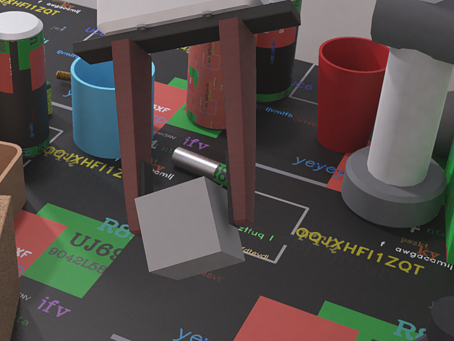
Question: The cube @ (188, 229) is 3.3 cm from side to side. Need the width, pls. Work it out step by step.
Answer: Actual size = 3.3 cm (as stated)
Answer: 3.3 cm
